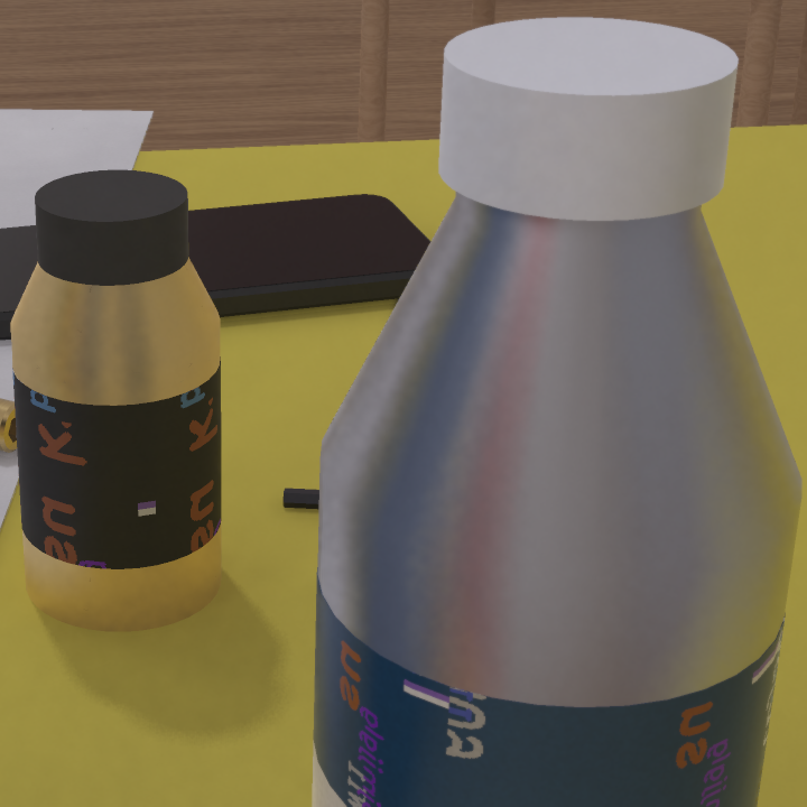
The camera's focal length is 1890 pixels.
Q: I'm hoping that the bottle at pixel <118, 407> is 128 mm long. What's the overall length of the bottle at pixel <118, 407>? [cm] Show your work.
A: Distance ~ 38.3 cm
Edge pixels: (107, 171), (129, 630)
Span in the image = sqrt((129 - 107)**2 + (630 - 171)**2) = 460 px
True span = distance * span in the image / focal length = 38.3 * 460 / 1890 = 9.3 cm
